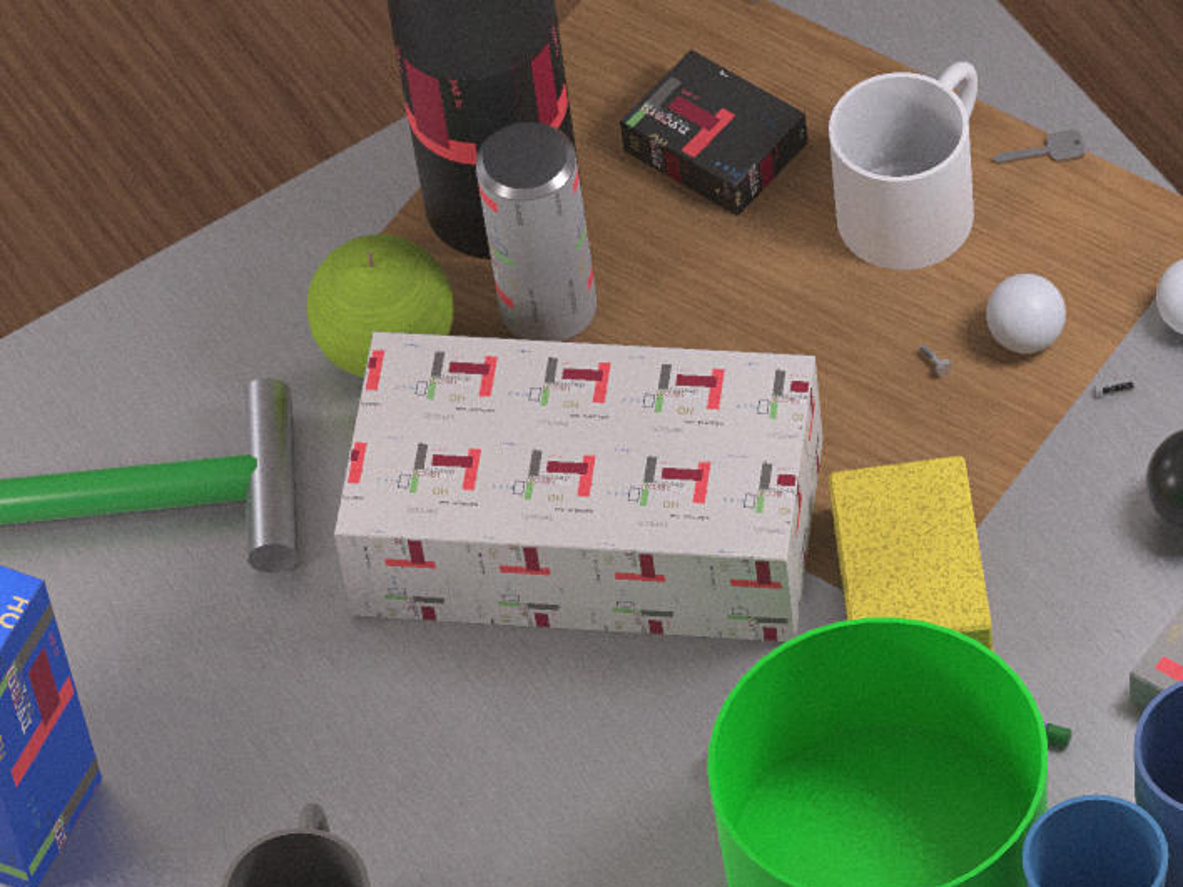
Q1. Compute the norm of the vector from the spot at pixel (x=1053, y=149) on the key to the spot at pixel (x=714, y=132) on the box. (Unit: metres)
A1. 0.19 m

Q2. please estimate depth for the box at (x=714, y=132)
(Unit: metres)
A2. 3.21 m

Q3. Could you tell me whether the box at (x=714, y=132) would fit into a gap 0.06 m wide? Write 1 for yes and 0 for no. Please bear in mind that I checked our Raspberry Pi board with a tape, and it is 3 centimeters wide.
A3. 0

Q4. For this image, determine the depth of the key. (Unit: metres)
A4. 3.23 m

